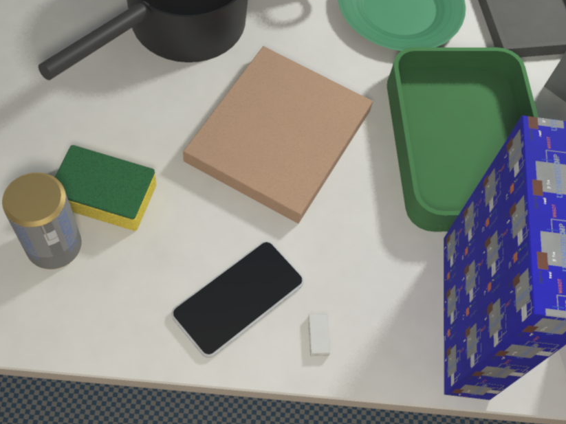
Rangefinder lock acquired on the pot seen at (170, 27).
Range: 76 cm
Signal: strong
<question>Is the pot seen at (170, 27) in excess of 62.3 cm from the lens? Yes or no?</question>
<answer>Yes.</answer>
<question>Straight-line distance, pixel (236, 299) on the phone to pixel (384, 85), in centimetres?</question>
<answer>29.2 cm.</answer>
